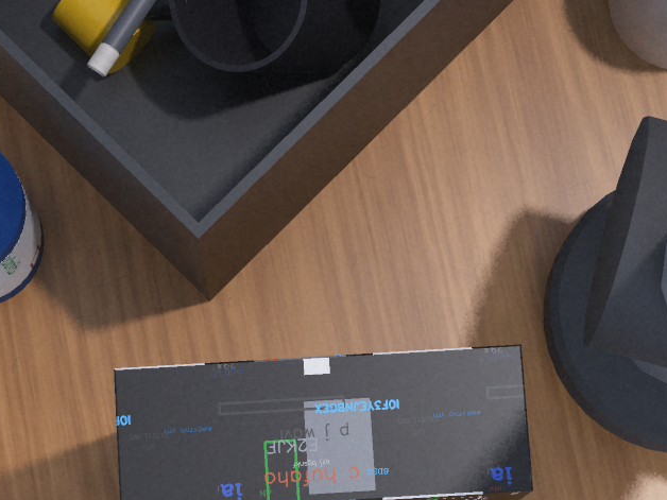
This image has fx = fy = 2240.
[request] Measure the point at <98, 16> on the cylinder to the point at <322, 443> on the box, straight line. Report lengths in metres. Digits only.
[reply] 0.304
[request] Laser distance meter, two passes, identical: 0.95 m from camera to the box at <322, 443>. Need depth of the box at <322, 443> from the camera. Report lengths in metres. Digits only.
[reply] 0.95
